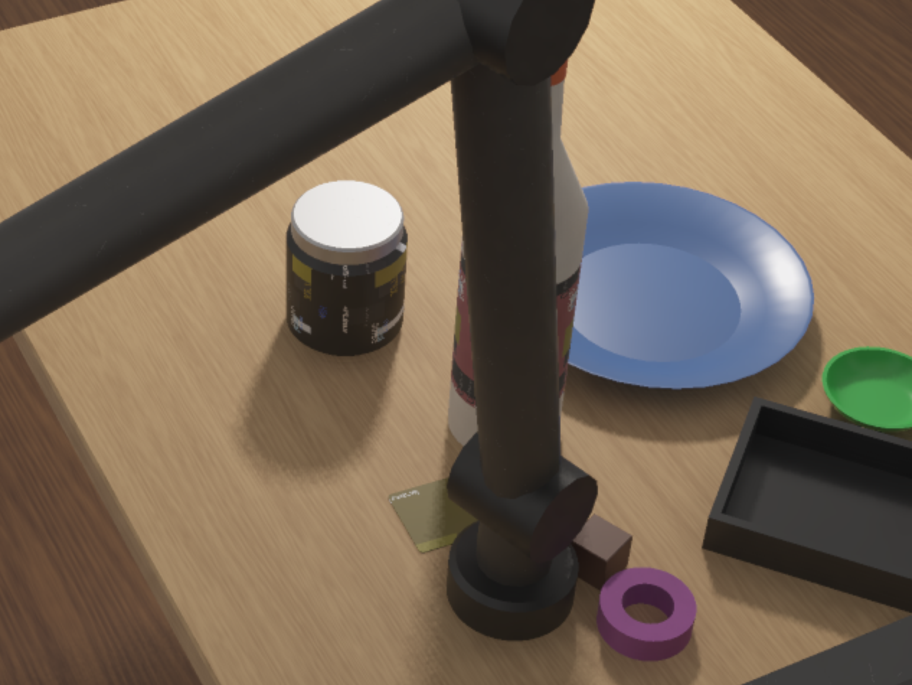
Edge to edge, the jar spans 8.1 cm.
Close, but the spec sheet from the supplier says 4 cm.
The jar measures 4 cm across.
